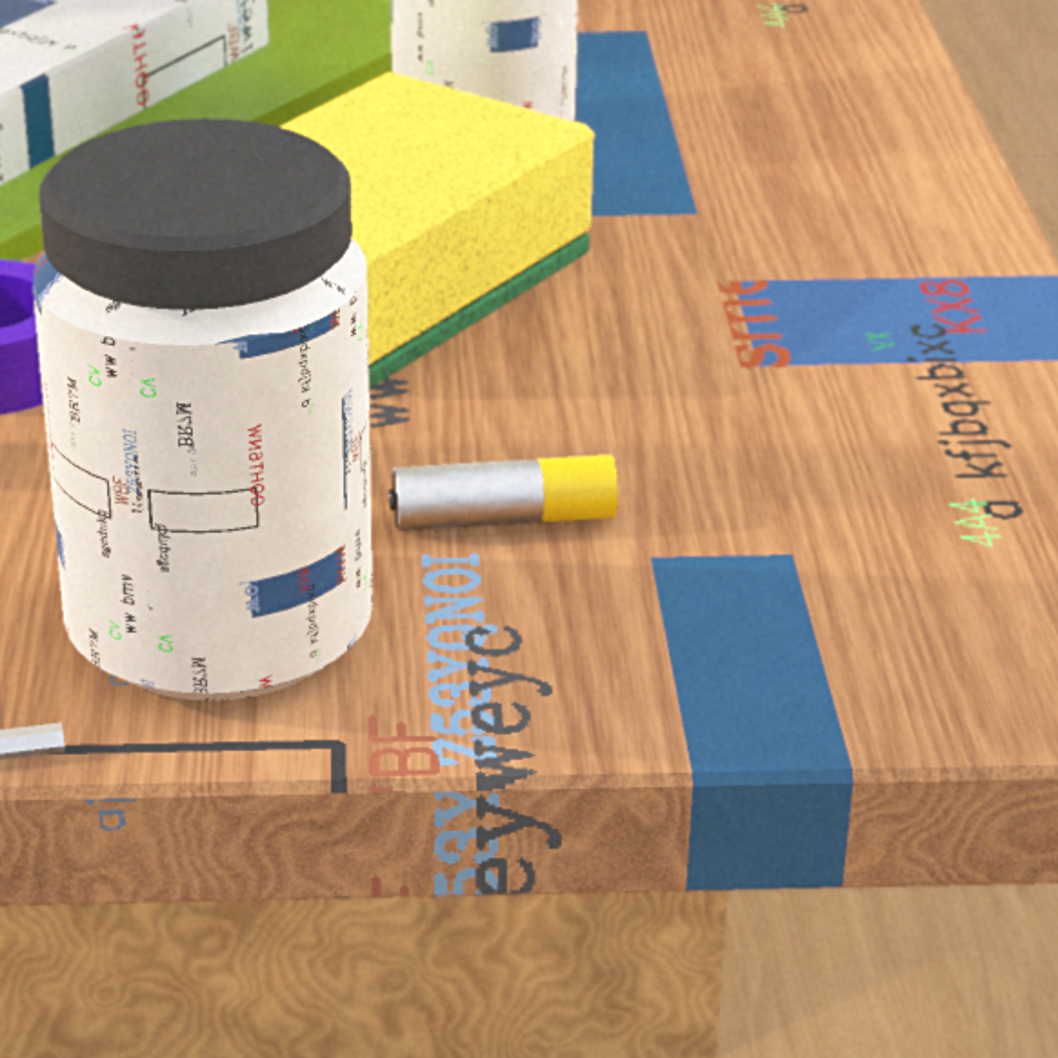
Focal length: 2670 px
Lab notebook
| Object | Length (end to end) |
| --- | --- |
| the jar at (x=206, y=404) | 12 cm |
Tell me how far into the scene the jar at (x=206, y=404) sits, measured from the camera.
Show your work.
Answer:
Actual size = 12.0 cm (from the question)
Edges: (197, 118), (207, 698)
Apparent size = √((207 - 197)² + (698 - 118)²) = 580 px
Depth = focal length · actual size / apparent size = 2670 · 12.0 / 580 = 55.2 cm
